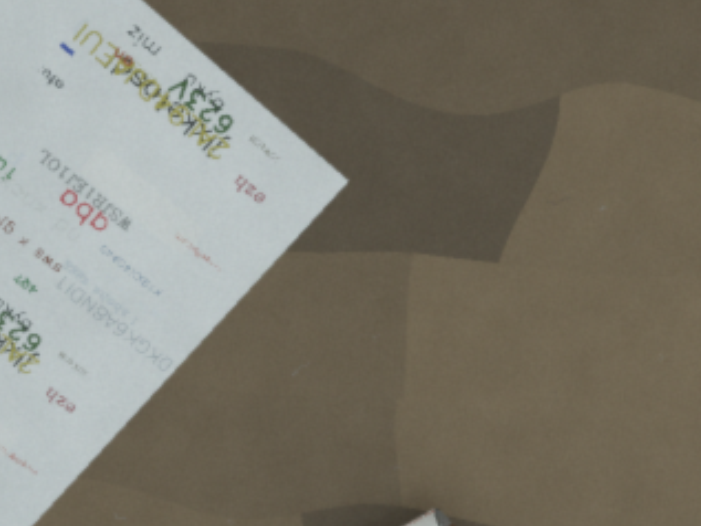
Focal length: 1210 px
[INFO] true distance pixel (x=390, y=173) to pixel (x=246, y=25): 4 cm
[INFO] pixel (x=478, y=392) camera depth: 26.1 cm
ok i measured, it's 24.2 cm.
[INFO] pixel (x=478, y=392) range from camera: 24.2 cm
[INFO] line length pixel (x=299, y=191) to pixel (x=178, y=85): 2.9 cm
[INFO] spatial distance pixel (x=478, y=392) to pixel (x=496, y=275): 2.5 cm
